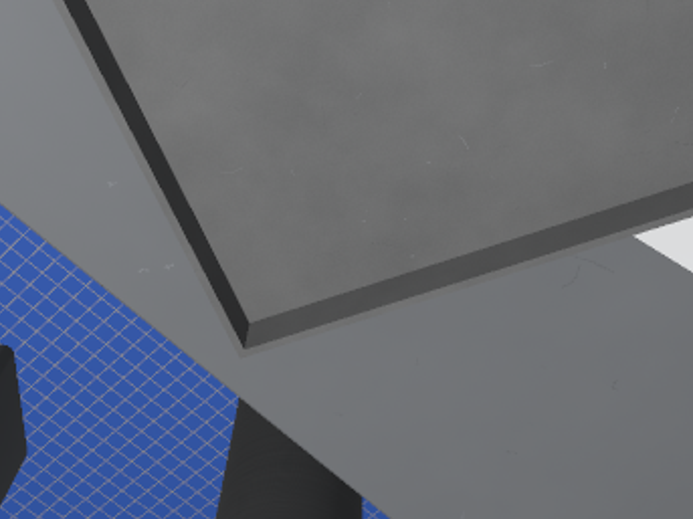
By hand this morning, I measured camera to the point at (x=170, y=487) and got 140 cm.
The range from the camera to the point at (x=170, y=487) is 140 cm.
